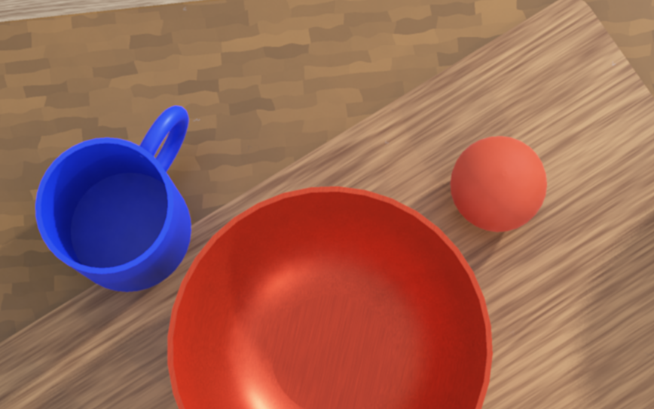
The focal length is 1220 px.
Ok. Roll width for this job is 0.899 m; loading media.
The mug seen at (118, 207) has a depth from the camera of 0.748 m.
